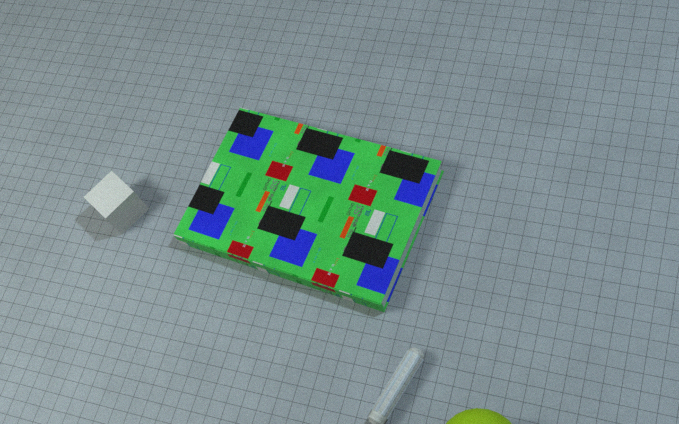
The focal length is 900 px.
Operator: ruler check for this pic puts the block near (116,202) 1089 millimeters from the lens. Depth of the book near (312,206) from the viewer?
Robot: Depth: 1052 millimeters.
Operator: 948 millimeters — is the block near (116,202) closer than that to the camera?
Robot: No.
